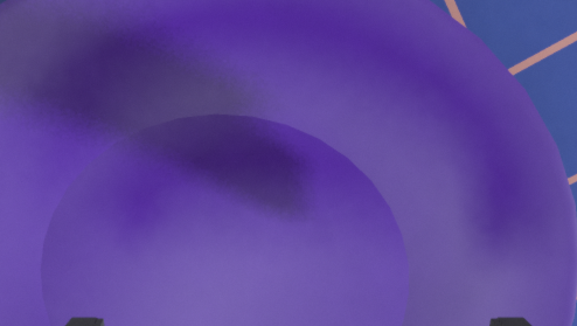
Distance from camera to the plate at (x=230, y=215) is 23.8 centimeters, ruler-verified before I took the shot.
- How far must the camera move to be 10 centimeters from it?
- 13.8 centimeters.
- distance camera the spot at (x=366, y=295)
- 25.3 centimeters.
